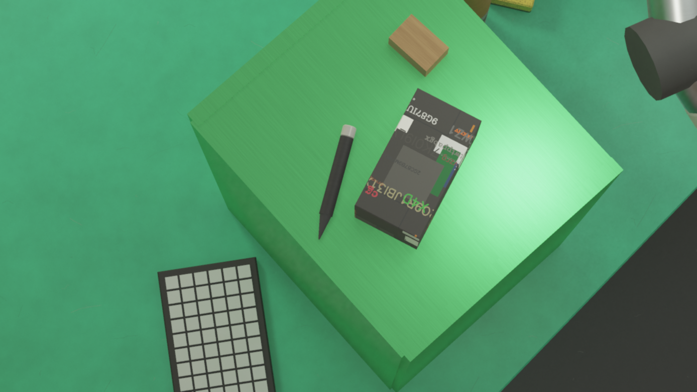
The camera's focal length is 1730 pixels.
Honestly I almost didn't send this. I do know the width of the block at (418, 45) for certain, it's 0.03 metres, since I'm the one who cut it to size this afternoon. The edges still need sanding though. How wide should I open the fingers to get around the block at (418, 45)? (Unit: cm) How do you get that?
Actual size ≈ 3.0 cm (from the question)
No estimate is needed, so the answer is 3.0 cm.
